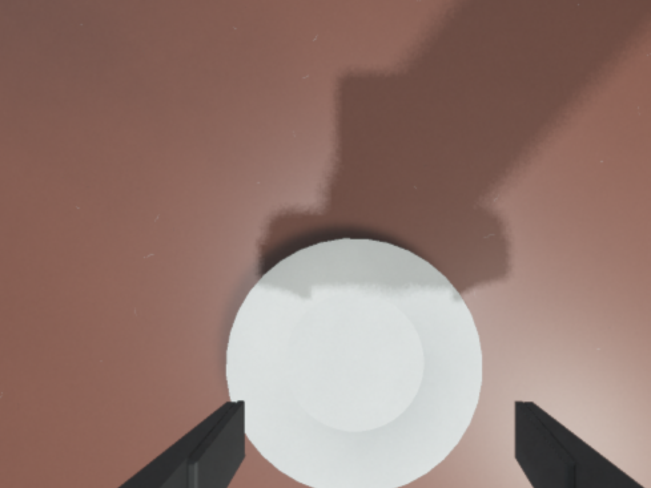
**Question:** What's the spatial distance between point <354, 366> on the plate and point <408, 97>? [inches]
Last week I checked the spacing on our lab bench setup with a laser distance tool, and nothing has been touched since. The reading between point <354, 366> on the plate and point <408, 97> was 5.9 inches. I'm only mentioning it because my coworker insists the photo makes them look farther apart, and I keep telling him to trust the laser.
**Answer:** 5.9

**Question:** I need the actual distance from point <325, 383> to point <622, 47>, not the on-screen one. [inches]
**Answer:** 9.6

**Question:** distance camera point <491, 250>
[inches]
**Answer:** 10.5

